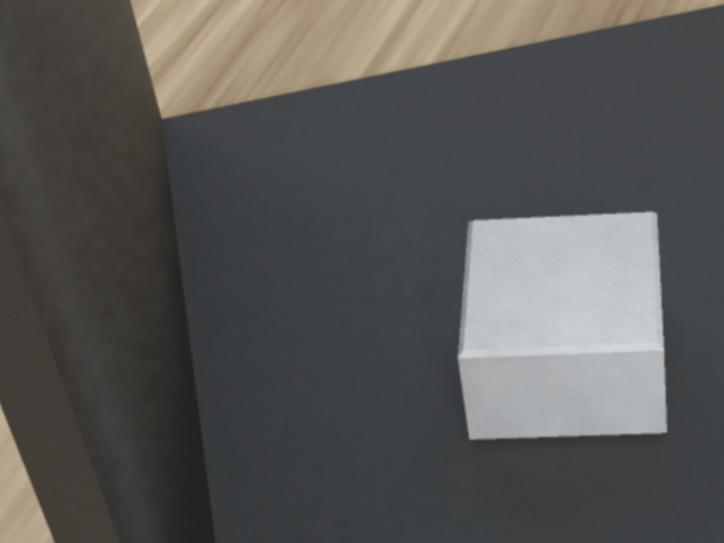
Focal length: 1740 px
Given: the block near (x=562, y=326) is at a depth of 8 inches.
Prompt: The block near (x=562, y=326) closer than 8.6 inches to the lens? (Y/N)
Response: Y

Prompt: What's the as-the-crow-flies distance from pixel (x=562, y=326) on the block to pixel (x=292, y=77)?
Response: 3.9 inches

